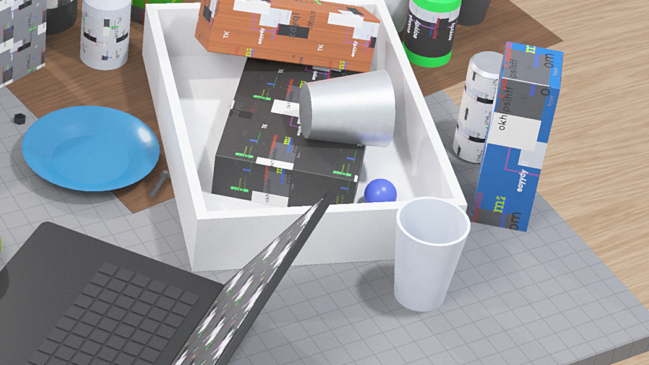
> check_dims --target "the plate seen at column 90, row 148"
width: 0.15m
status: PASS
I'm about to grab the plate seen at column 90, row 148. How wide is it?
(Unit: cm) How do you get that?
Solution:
Physical size ~ 15.0 cm, as given
There's nothing to calculate: the width is 15.0 cm.
